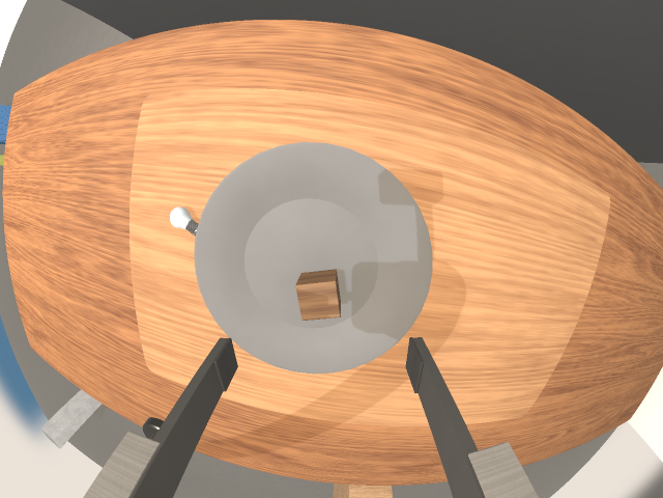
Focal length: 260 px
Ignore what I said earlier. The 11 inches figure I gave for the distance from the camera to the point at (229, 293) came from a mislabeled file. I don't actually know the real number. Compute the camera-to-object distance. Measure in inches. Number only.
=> 9.6
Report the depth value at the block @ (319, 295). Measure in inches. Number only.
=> 8.4
